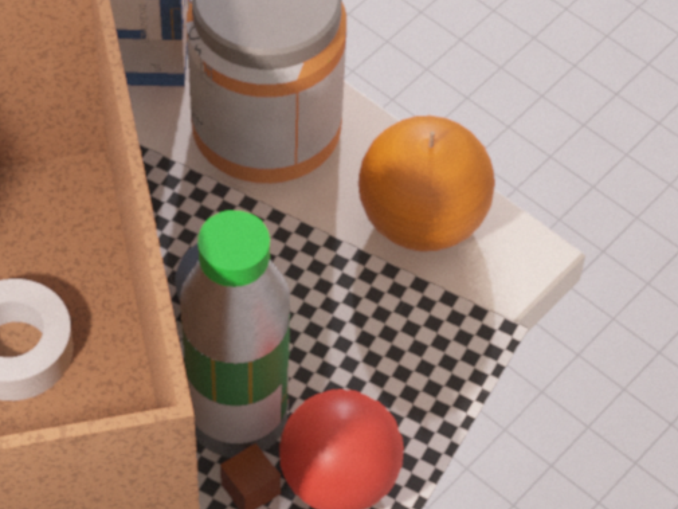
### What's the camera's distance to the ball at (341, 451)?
Approximately 0.888 m.

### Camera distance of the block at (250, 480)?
Its depth is about 0.917 m.

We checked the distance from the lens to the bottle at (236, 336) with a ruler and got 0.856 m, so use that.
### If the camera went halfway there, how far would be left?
Going by the figure you gave, it's 0.428 m.

